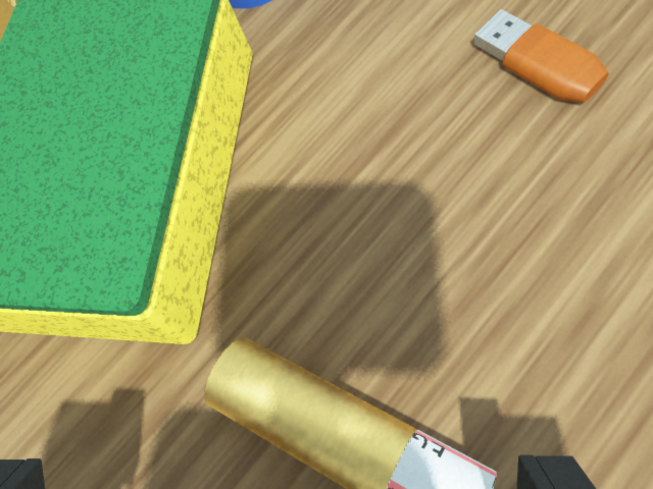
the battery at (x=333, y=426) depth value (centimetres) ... 11.9
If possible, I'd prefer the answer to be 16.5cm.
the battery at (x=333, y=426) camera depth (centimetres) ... 11.9
